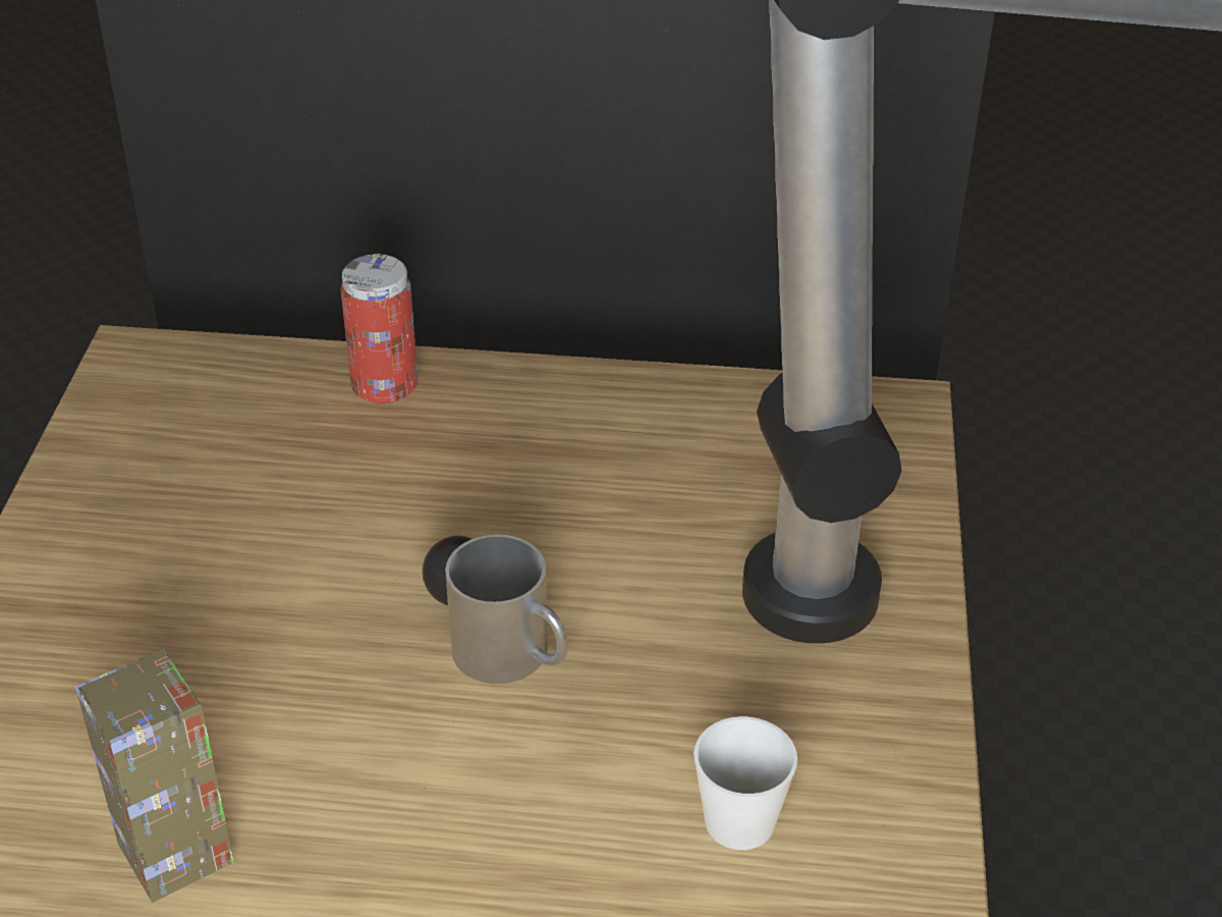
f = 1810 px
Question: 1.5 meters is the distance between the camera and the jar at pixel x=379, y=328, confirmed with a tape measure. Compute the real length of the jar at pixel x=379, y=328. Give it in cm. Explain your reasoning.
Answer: Distance from the camera = 150.0 cm (your figure)
Edge pixels: (373, 254), (384, 403)
Apparent size = sqrt((384 - 373)^2 + (403 - 254)^2) = 149 px
Real size = distance from the camera * apparent size / focal length = 150.0 * 149 / 1810 = 12.3 cm
